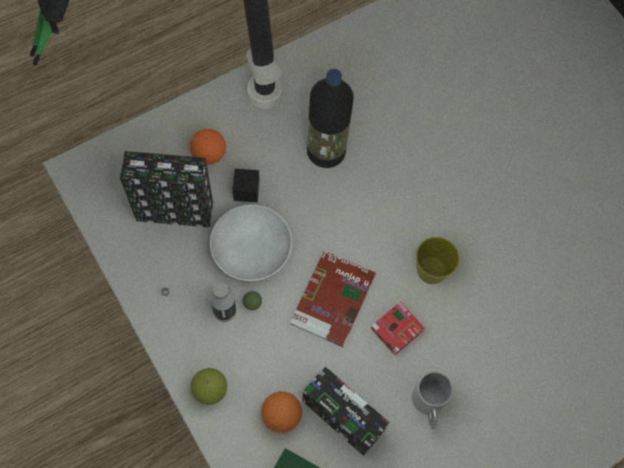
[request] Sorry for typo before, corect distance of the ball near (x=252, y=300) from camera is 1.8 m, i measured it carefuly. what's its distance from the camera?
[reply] 1.8 m
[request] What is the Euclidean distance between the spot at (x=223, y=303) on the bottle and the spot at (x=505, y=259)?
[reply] Approx. 0.61 m
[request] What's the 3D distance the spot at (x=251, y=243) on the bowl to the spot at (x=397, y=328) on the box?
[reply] Approx. 0.36 m
